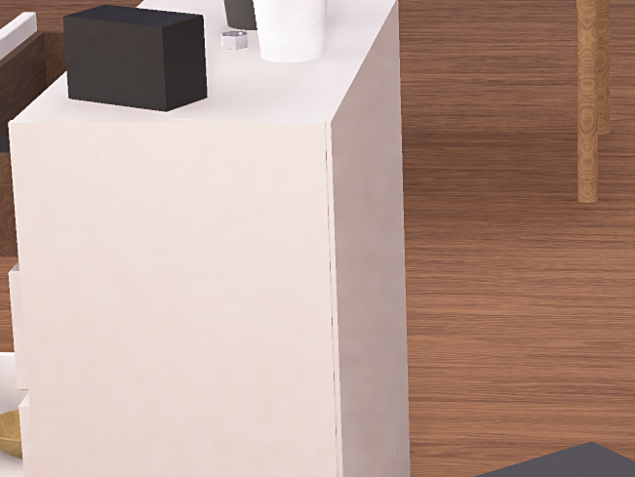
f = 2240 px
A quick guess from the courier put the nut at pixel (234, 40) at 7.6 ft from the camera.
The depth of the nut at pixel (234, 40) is 5.6 ft.
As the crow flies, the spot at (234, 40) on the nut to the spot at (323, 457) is 1.2 ft.
